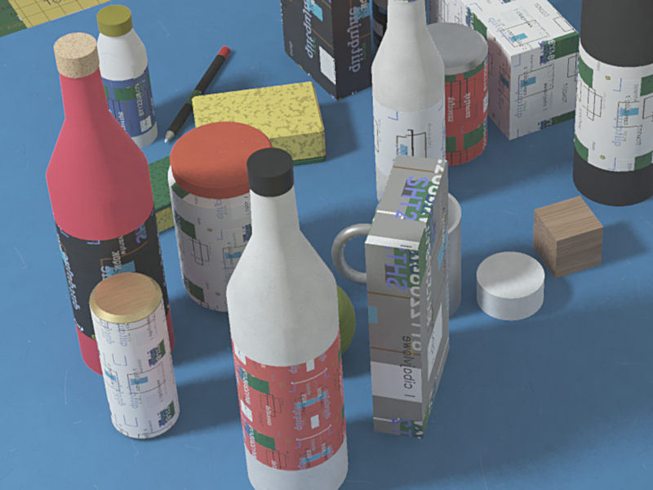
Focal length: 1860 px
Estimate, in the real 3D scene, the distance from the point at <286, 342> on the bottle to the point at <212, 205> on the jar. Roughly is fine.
~0.2 meters

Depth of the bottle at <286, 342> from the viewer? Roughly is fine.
~1.3 meters

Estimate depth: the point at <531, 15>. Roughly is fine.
~1.6 meters

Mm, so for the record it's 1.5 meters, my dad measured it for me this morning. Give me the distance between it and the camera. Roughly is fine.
1.5 meters

